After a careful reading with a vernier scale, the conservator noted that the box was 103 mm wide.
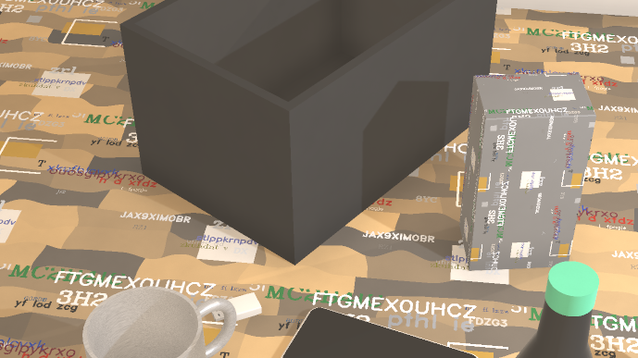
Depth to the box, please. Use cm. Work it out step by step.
True size ≈ 10.3 cm (given)
Edge pixels: (464, 165), (584, 177)
Size in pixels = √((584 − 464)² + (177 − 165)²) = 121 px
Focal length ≈ 1110 px
Distance = focal length × true size / size in pixels = 1110 × 10.3 / 121 = 94.5 cm
